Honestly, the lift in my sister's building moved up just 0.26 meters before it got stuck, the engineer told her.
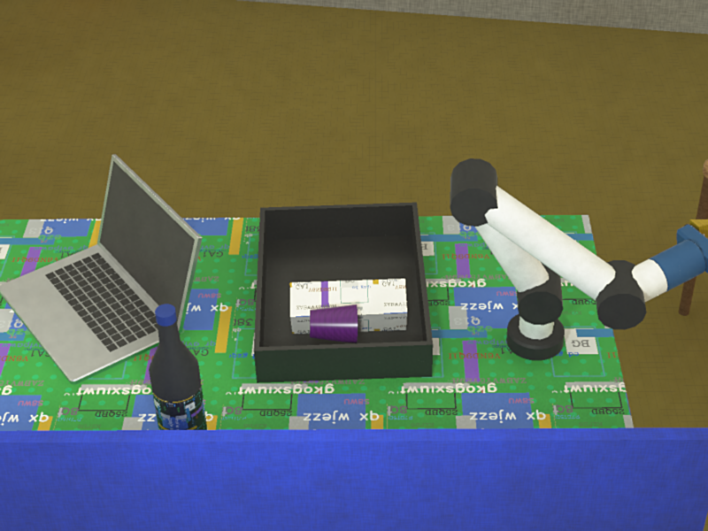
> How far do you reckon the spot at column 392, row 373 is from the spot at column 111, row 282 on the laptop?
0.57 meters.
